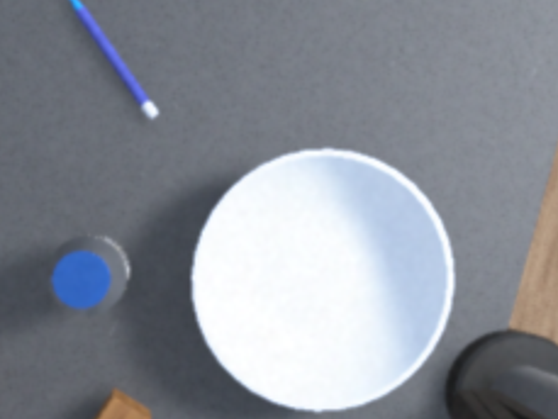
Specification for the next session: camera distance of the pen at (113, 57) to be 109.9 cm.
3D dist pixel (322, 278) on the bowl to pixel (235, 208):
8.6 cm
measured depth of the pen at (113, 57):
51.7 cm
